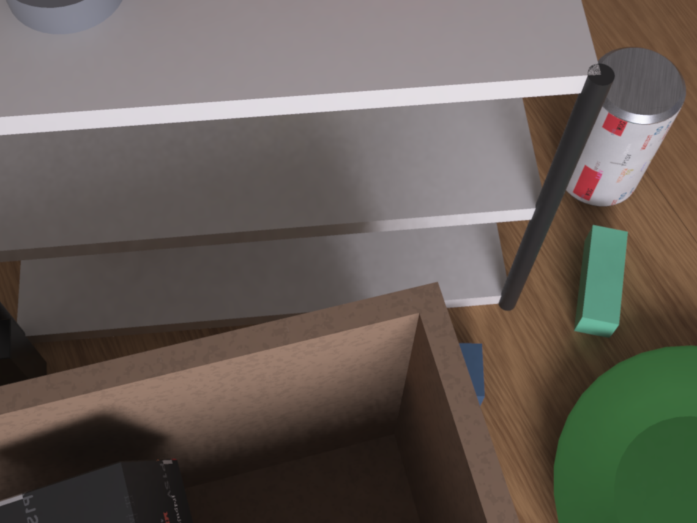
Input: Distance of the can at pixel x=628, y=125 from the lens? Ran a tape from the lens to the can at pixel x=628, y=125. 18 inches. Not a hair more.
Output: 18 inches from the camera.
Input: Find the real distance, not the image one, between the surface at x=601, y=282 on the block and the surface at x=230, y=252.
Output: It comes to 7.8 inches.
